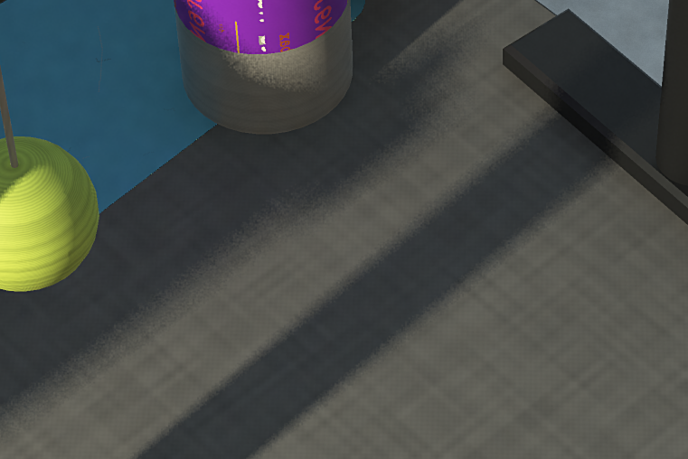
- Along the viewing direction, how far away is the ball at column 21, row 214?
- Estimated at 27.2 in.
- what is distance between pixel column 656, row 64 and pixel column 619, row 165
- ~51 in
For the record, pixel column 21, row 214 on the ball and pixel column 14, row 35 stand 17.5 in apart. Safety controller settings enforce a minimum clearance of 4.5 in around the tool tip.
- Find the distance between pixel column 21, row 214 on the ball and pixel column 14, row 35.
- Straight line: 17.5 in.
